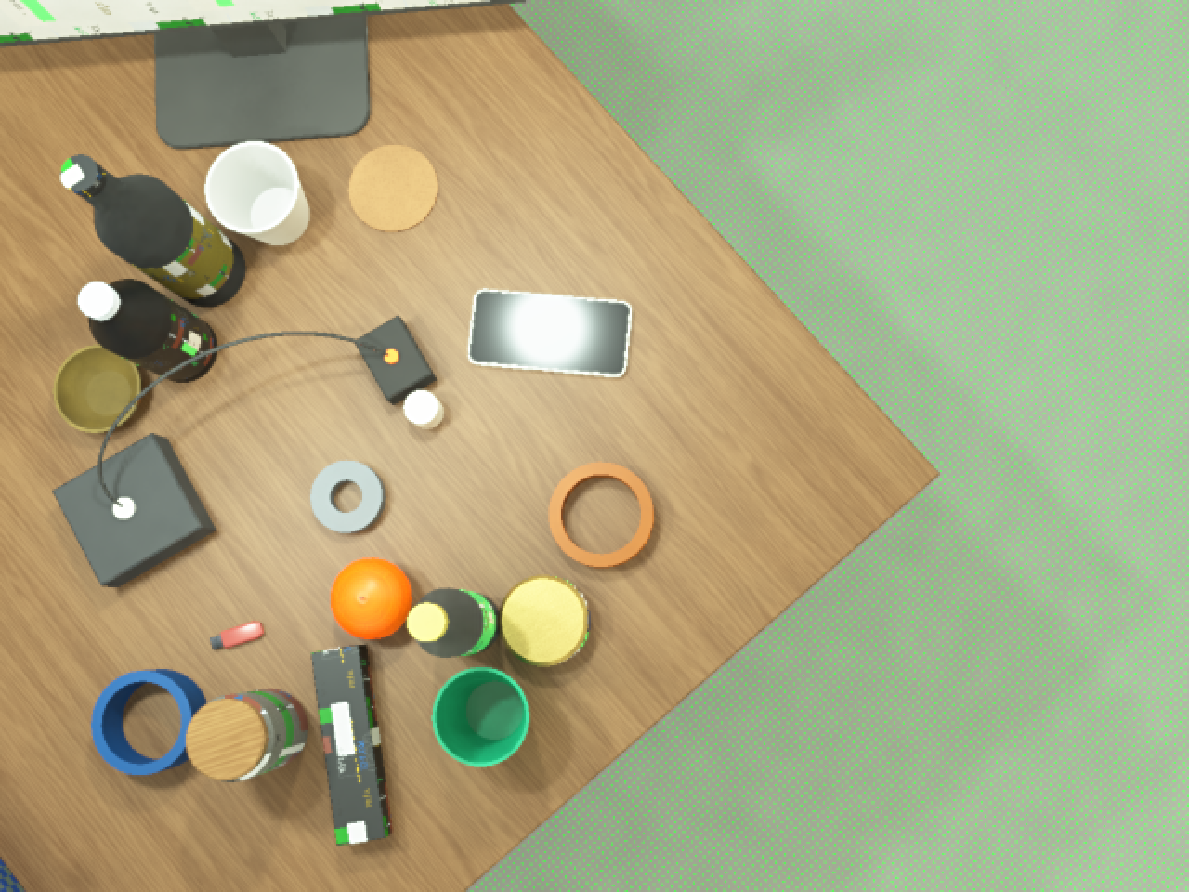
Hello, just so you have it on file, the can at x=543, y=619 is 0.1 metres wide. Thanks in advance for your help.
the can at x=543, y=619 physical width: 0.1 metres
